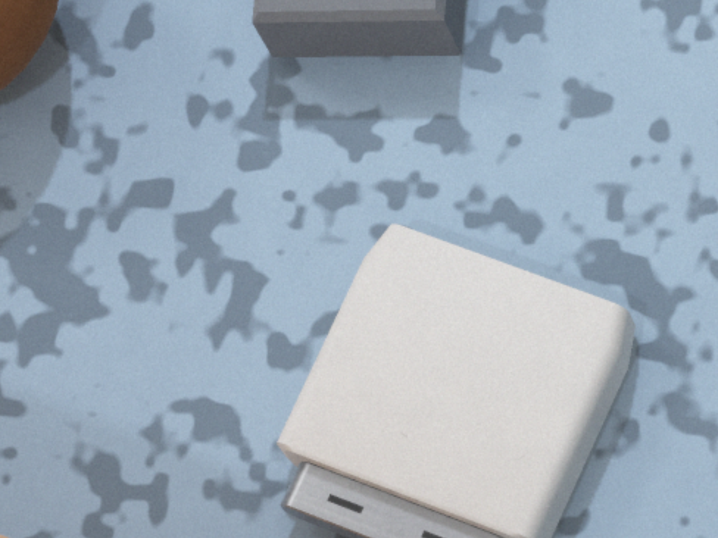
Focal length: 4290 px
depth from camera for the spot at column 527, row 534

583 millimeters

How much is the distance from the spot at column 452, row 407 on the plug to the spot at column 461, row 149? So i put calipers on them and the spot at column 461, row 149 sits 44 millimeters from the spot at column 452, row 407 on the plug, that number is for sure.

44 millimeters

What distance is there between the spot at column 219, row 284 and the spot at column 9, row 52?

45 millimeters

